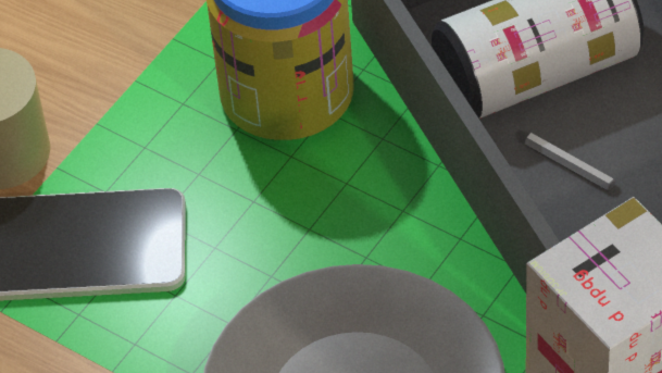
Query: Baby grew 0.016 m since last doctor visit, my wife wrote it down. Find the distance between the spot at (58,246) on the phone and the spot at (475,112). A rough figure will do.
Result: roughly 0.3 m
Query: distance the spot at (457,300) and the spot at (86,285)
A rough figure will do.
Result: roughly 0.2 m
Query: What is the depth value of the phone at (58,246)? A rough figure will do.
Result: roughly 1.6 m
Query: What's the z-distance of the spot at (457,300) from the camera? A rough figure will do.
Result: roughly 1.6 m
